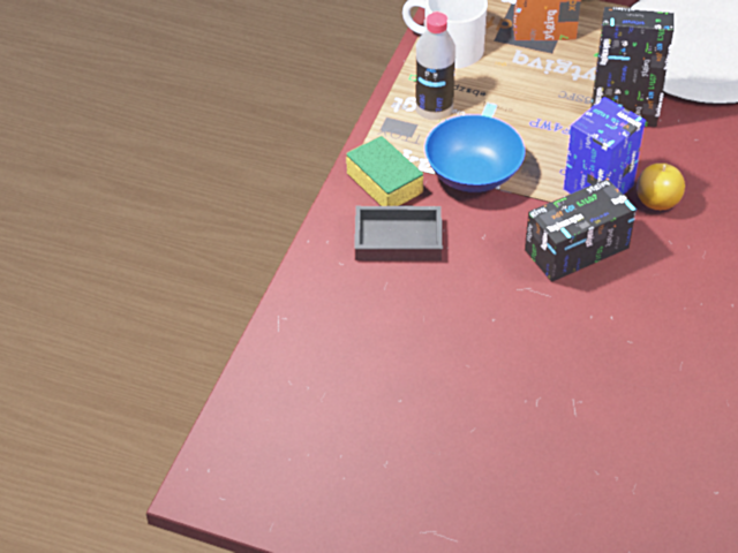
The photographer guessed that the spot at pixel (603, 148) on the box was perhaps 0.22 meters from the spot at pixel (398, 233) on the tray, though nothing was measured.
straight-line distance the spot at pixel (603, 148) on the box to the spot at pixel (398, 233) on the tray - 0.29 meters.
